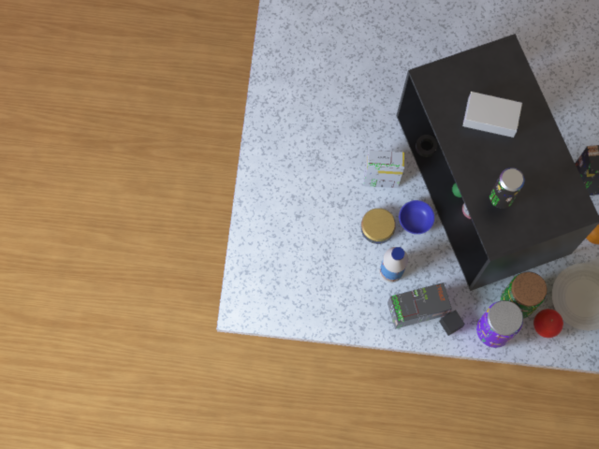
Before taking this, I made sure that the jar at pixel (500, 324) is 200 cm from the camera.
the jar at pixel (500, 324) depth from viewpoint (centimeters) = 200
